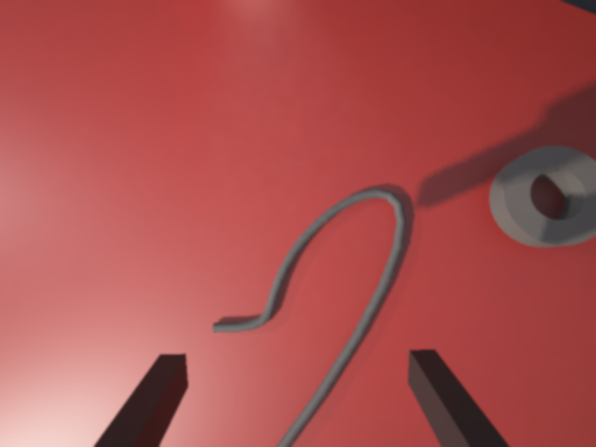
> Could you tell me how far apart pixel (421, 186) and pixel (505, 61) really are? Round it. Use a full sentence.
In the real scene, pixel (421, 186) and pixel (505, 61) are separated by 11 cm, point to point.
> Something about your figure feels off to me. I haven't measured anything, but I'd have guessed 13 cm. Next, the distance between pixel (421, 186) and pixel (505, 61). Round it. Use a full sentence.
The direct distance between pixel (421, 186) and pixel (505, 61) works out to 11 cm.
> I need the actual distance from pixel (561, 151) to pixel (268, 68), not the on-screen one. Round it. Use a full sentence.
In the real scene, pixel (561, 151) and pixel (268, 68) are separated by 21 cm, point to point.
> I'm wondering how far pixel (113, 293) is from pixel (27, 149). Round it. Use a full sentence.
The segment joining pixel (27, 149) and pixel (113, 293) has a length of 14 cm.
